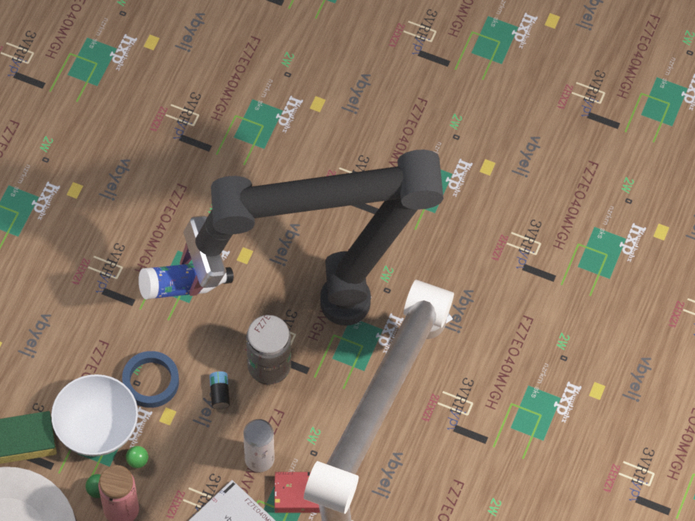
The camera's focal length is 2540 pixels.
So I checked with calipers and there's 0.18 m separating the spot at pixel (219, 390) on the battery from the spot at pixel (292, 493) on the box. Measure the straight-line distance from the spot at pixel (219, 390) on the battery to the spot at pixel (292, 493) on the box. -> 0.18 m.
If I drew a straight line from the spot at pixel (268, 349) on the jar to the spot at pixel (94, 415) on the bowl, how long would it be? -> Around 0.27 m.
